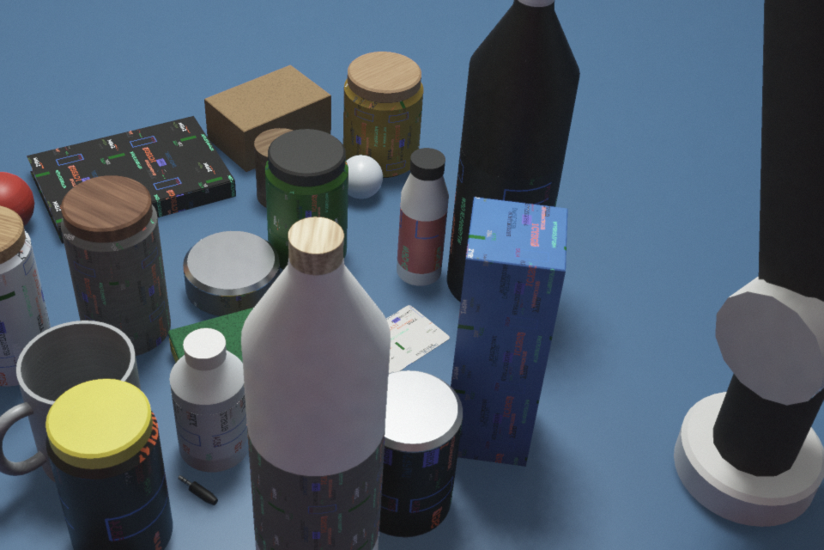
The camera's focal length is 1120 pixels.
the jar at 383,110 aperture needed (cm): 8
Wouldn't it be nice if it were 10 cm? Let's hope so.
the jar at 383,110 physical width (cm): 8
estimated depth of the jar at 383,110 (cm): 108
